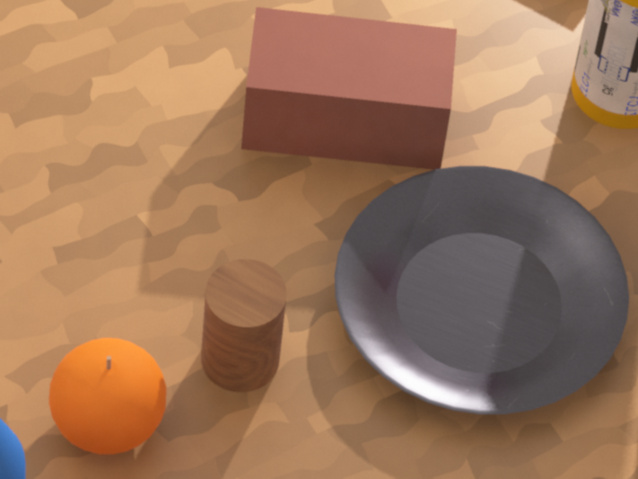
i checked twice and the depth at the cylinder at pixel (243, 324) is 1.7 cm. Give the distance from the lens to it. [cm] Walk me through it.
1.7 cm can't be right, so I'll go by the picture.
Actual size ~ 4.3 cm
Opposite edges: (203, 321), (282, 329)
Size in pixels = sqrt((282 - 203)**2 + (329 - 321)**2) = 79 px
Focal length ~ 3100 px
Distance from the camera = focal length * actual size / size in pixels = 3100 * 4.3 / 79 = 168.7 cm
